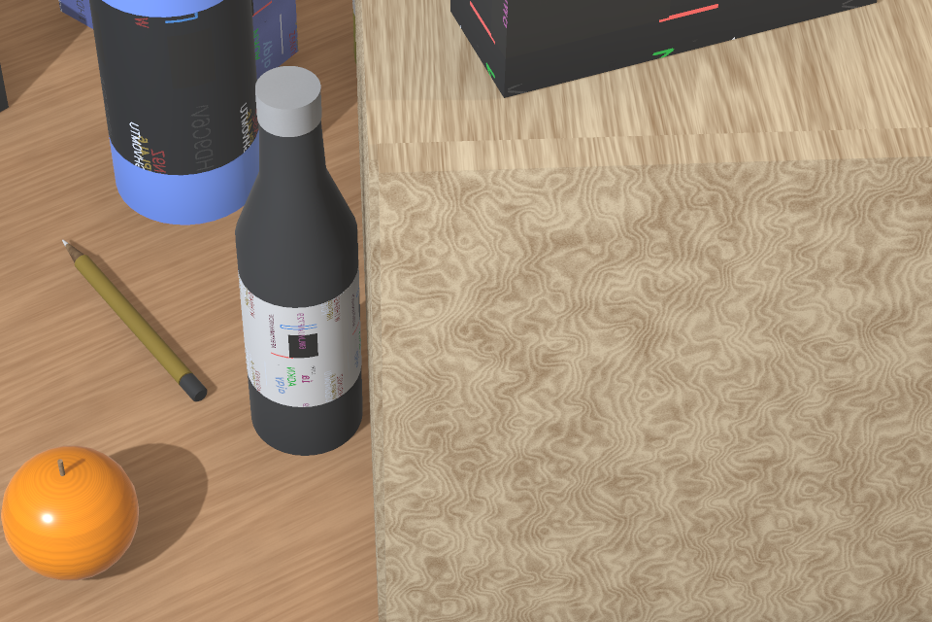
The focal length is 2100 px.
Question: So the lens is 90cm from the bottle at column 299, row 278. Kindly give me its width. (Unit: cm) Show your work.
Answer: Distance ≈ 90.0 cm (your figure)
Endpoints: (238, 262), (357, 258)
Apparent size = √((357 - 238)² + (262 - 258)²) = 119 px
True size = distance × apparent size / focal length = 90.0 × 119 / 2100 = 5.1 cm
